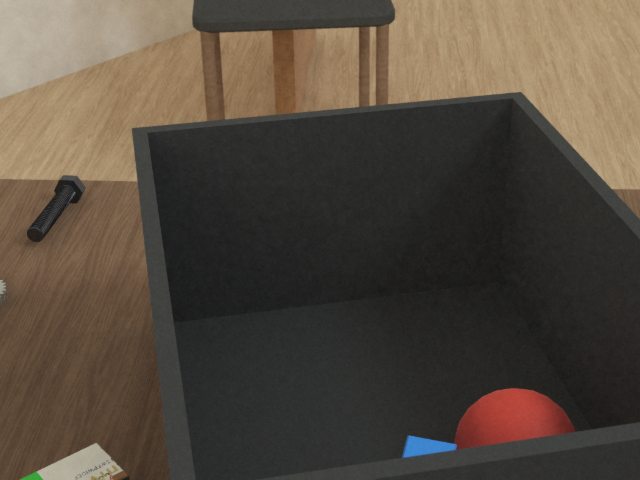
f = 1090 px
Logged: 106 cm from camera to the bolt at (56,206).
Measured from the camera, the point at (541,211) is 83 cm away.
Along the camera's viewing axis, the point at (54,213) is 105 cm out.
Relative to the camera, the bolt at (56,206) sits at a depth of 106 cm.
